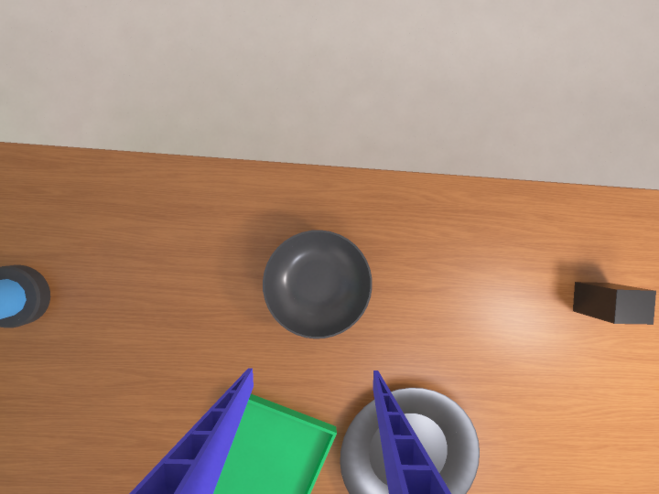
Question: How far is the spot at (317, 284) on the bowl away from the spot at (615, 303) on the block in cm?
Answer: 42.9

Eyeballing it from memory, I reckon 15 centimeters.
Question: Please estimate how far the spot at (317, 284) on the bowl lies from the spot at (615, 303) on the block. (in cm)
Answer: 42.9

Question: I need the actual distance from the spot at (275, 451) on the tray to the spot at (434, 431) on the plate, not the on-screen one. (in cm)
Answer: 25.9

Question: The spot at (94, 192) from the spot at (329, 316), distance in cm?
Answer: 39.8

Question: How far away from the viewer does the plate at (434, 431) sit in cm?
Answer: 49.6

